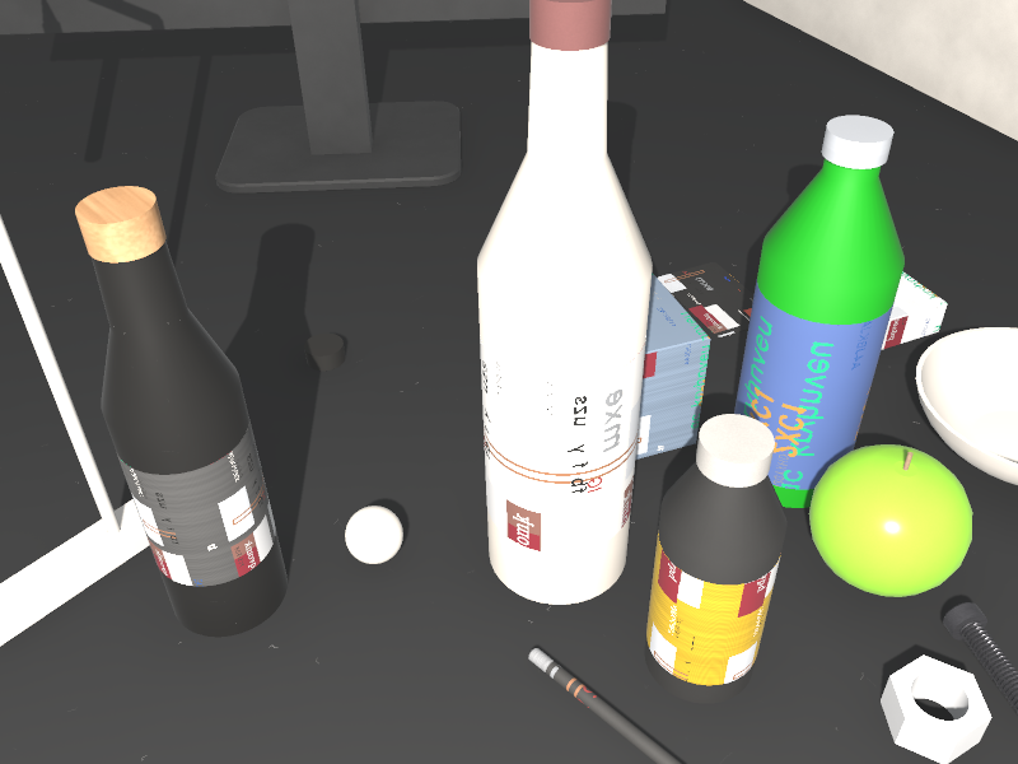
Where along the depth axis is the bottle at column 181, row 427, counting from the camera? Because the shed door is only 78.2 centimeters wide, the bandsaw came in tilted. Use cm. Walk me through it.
Actual size ≈ 5.7 cm
Edge pixels: (110, 432), (240, 388)
Apparent size = sqrt((240 - 110)^2 + (432 - 388)^2) = 137 px
Focal length ≈ 990 px
Distance from the camera = focal length * actual size / apparent size = 990 * 5.7 / 137 = 41.2 cm
